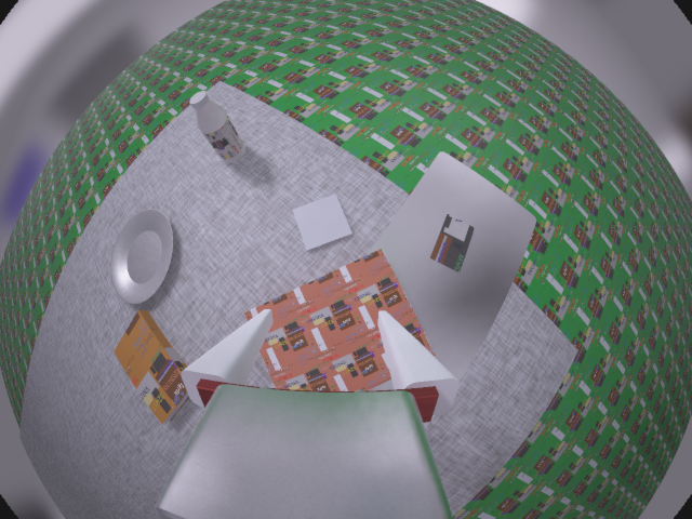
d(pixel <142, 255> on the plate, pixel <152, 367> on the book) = 0.221 m
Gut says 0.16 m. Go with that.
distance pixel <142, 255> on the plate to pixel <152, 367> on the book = 0.221 m
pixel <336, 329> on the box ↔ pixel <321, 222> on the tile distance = 0.167 m
